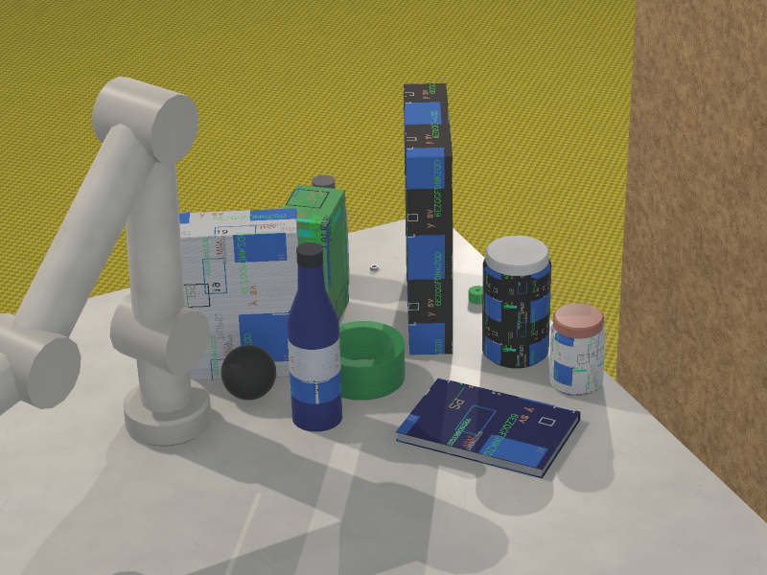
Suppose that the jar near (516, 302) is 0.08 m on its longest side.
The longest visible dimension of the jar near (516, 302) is 0.08 m.
